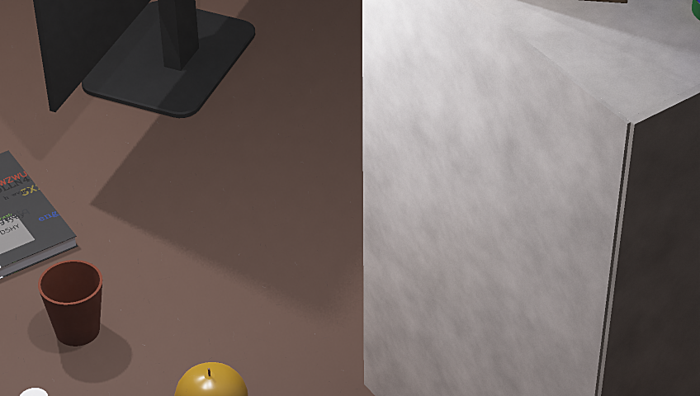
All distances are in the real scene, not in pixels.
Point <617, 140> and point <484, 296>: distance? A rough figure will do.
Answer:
Roughly 1 foot
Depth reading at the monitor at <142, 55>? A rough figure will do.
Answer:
Roughly 8 feet
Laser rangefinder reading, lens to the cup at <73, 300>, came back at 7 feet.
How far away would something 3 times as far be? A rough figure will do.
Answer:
21 feet
